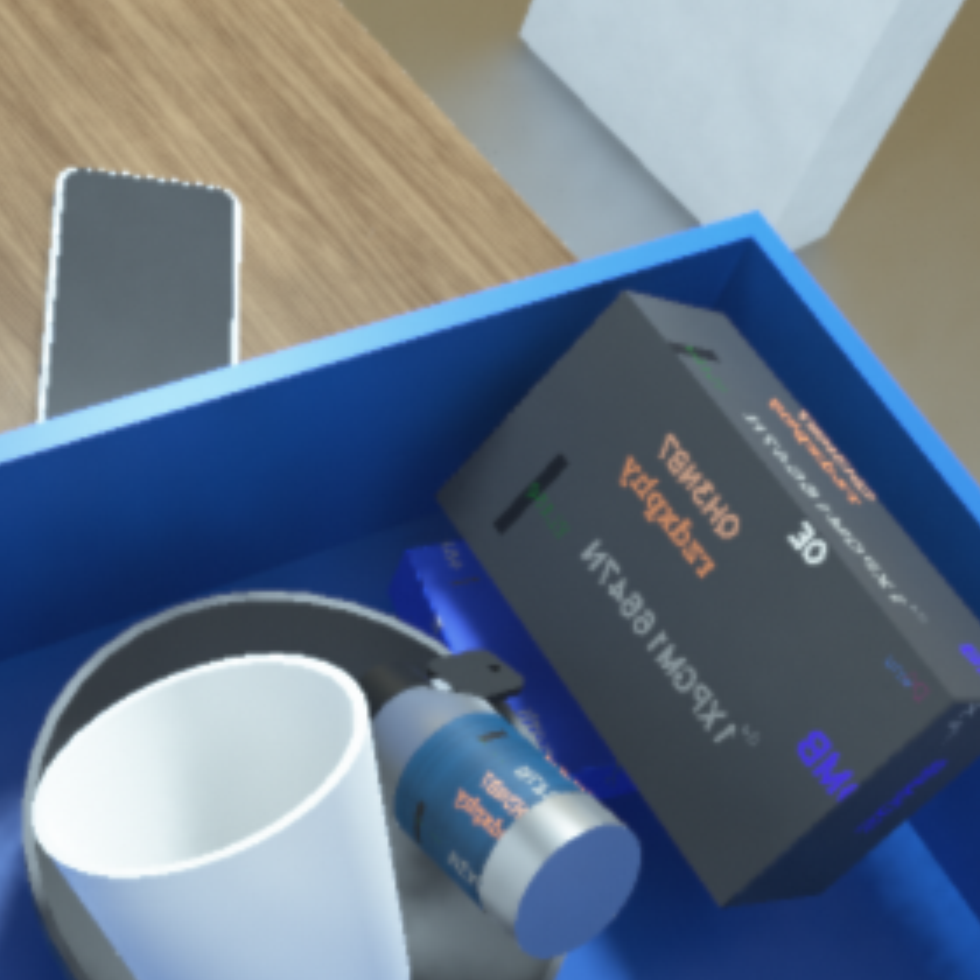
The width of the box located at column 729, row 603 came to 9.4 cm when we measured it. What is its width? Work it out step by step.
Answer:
Physical size = 9.4 cm (from the question)
No estimate is needed, so the answer is 9.4 cm.
